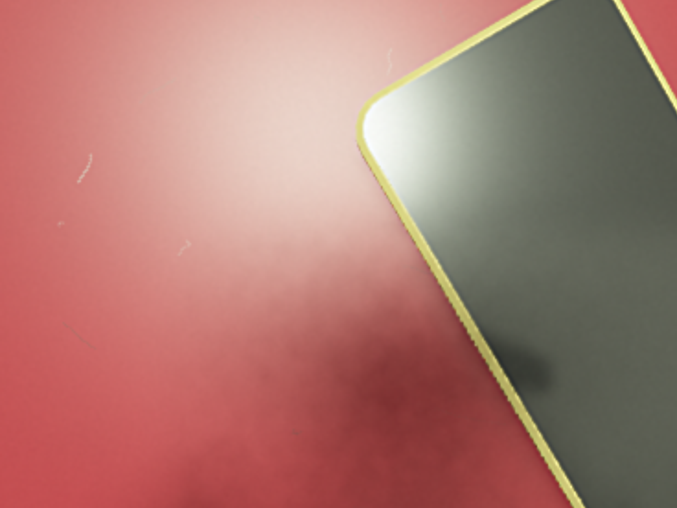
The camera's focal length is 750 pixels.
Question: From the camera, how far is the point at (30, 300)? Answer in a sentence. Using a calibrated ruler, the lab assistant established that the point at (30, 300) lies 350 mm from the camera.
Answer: The point at (30, 300) has a depth from the camera of 350 mm.

